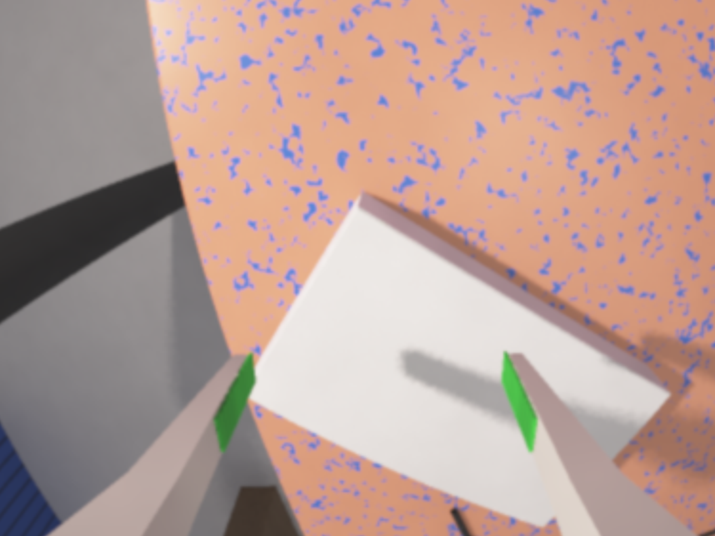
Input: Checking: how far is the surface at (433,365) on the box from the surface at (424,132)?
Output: The distance from the surface at (433,365) on the box to the surface at (424,132) is 3.3 in.
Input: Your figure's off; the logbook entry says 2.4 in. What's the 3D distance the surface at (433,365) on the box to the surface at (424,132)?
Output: The vector from the surface at (433,365) on the box to the surface at (424,132) has a length of 2.4 in.
